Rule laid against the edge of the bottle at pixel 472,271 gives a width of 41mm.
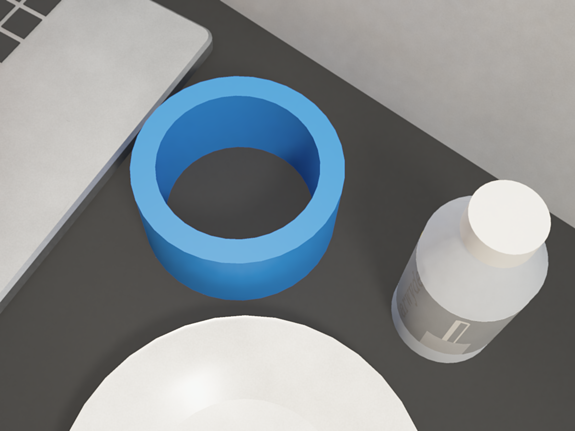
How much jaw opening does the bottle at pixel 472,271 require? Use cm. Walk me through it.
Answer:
Real size = 4.1 cm (your figure)
So the width is 4.1 cm.
